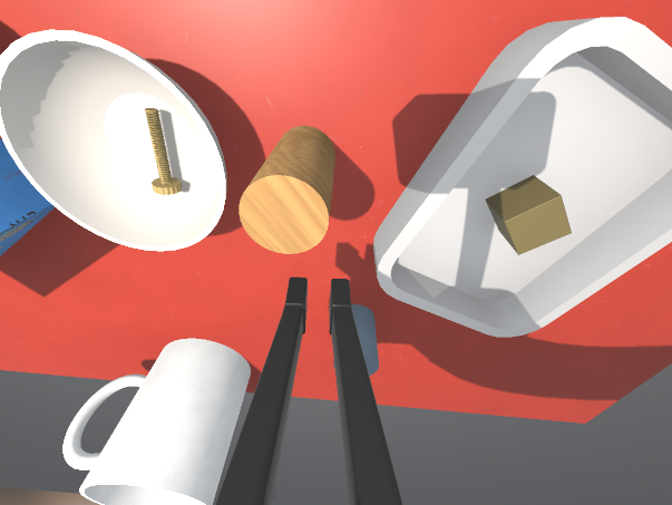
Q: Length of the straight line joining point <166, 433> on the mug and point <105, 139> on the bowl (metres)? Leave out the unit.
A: 0.193
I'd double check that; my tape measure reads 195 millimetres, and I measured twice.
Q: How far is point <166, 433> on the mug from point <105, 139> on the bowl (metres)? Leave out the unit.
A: 0.195
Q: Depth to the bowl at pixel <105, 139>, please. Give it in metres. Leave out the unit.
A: 0.148
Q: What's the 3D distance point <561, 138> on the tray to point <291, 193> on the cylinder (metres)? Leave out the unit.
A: 0.141
